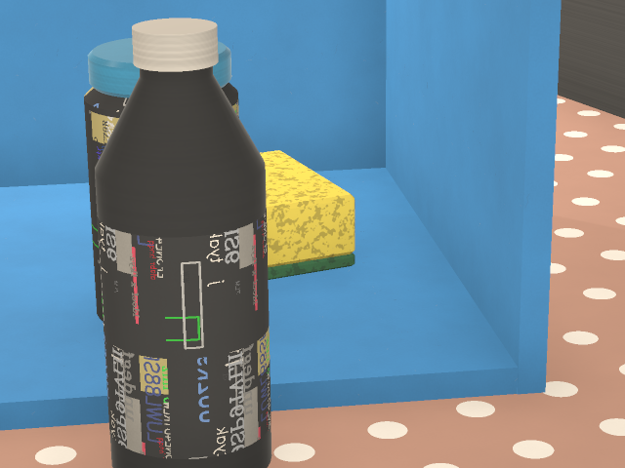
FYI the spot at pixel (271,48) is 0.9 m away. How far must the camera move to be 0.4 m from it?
0.5 m
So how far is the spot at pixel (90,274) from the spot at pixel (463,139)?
0.194 m
